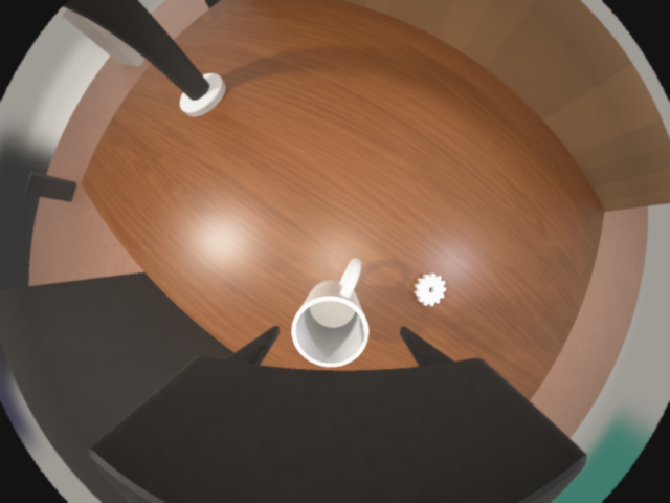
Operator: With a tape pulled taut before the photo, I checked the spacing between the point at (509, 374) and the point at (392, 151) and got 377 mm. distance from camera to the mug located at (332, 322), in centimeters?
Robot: Approximately 24.8 cm
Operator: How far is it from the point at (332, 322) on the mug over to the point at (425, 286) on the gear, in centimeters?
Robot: Approximately 11.2 cm
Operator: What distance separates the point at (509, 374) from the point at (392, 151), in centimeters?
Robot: 37.7 cm
